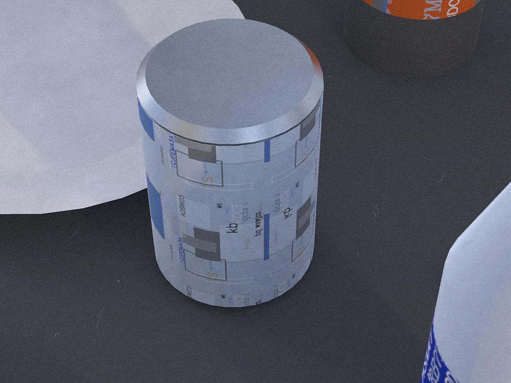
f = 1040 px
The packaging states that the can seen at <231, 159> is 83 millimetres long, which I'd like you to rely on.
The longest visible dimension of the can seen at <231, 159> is 83 millimetres.
